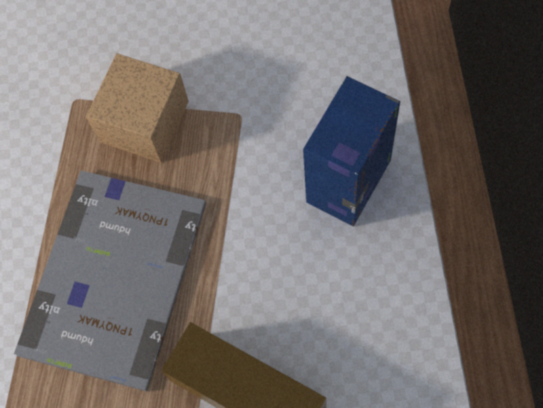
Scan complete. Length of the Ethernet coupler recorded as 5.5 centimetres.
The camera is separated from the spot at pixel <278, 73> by 118.6 centimetres.
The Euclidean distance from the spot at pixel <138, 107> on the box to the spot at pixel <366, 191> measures 28.1 centimetres.
